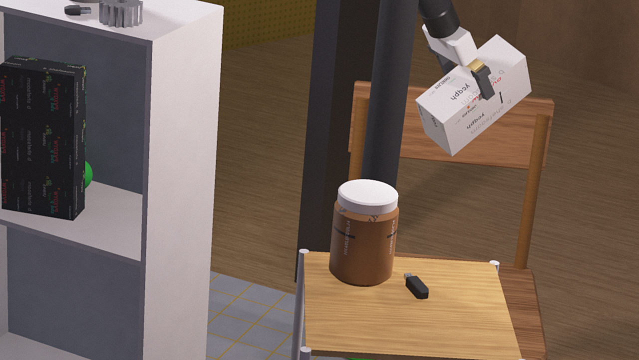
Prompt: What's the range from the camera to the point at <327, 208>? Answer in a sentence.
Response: In camera coordinates, the point at <327, 208> has a depth of 3.8 m.

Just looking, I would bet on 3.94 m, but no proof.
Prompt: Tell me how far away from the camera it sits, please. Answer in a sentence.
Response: The point at <327, 208> is at a depth of 3.8 m.

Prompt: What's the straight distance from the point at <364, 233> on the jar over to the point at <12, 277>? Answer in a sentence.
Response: The 3D distance between the point at <364, 233> on the jar and the point at <12, 277> comes to 0.62 m.

